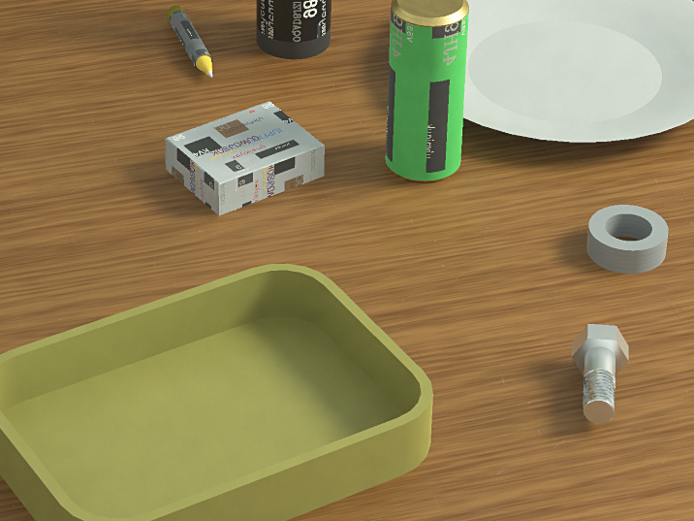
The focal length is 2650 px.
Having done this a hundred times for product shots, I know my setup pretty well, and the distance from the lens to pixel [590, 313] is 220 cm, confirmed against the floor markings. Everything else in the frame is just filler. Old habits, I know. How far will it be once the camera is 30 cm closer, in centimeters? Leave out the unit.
190

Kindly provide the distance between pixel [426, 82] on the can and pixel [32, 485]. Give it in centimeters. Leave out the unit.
55

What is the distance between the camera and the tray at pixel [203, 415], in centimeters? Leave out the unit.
208

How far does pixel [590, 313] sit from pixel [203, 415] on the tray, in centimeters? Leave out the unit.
35

